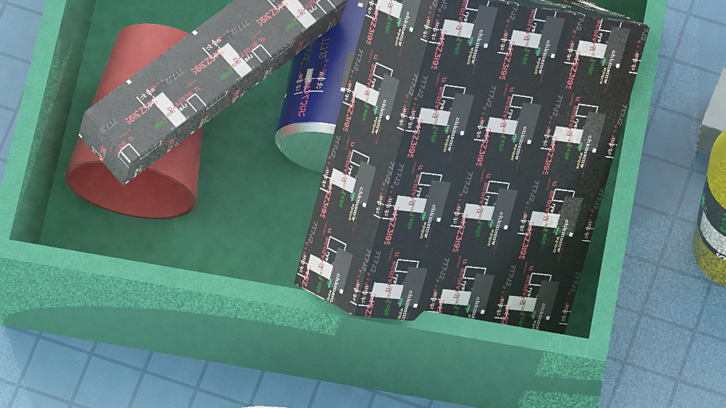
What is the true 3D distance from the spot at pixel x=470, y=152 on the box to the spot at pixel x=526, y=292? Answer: approx. 0.12m
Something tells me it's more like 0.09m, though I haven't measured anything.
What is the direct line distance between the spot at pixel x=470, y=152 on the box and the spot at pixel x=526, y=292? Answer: approx. 0.12m
